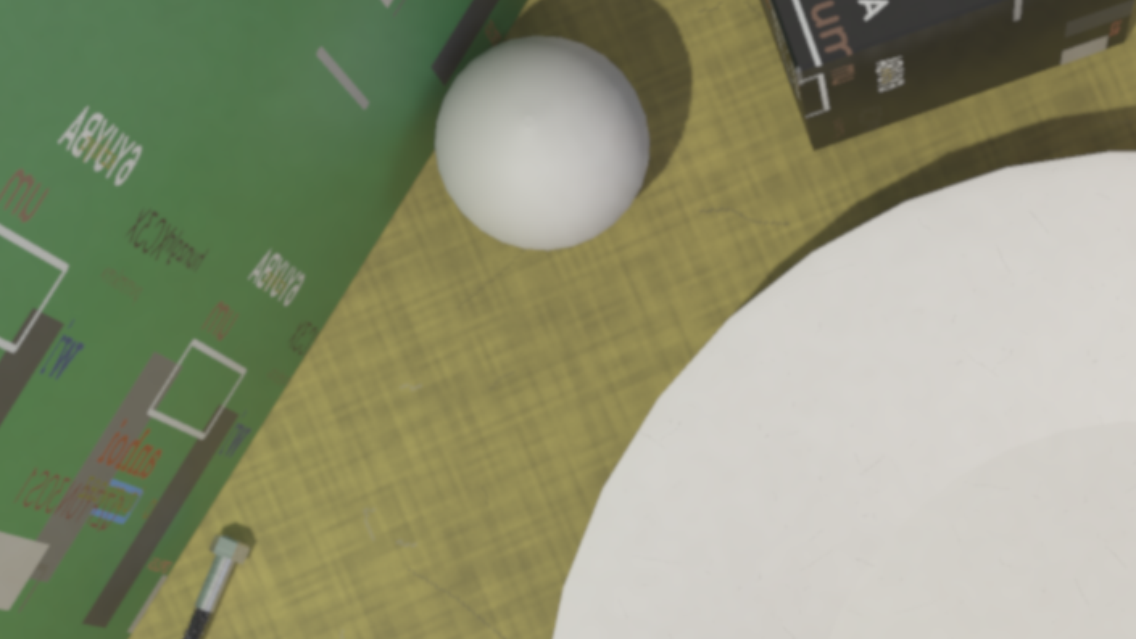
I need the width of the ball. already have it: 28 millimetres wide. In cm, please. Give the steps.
Physical size ≈ 2.8 cm (your figure)
There's nothing to calculate: the width is 2.8 cm.
